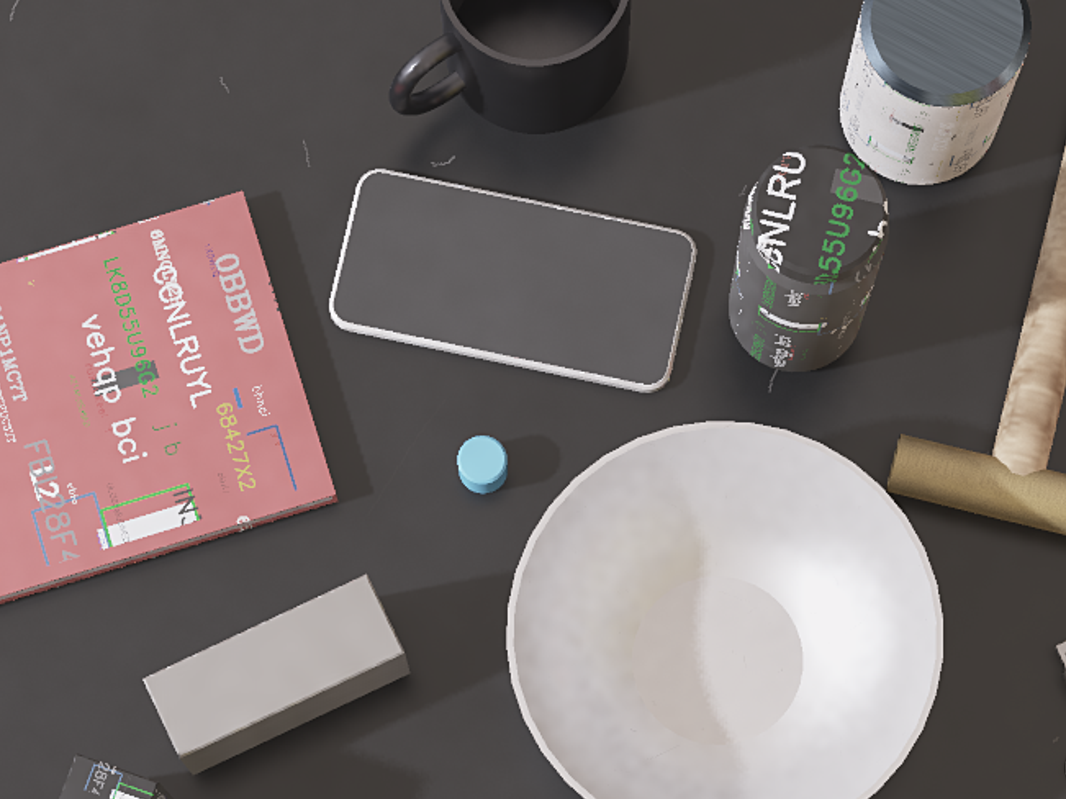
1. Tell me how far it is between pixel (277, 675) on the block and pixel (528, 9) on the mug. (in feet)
1.1 feet
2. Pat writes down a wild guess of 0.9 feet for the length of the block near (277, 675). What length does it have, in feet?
0.4 feet
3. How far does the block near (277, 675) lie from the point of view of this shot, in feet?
4.5 feet
